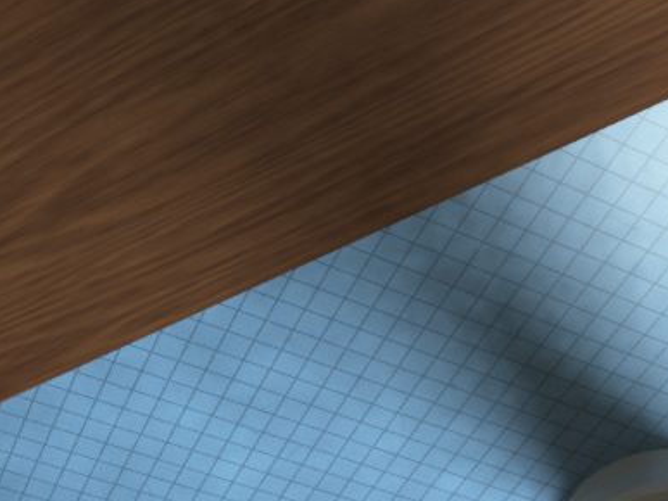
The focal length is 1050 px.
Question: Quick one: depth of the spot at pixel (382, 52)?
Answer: Relative to the camera, the spot at pixel (382, 52) sits at a depth of 0.35 meters.

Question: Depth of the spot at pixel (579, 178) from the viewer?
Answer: Seen from the camera, the spot at pixel (579, 178) lies at a depth of 0.379 meters.

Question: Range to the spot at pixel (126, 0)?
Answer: Measured from the camera, the spot at pixel (126, 0) is 0.341 meters away.

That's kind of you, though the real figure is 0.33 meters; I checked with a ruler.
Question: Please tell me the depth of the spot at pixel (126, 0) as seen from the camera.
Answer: The range from the camera to the spot at pixel (126, 0) is 0.33 meters.

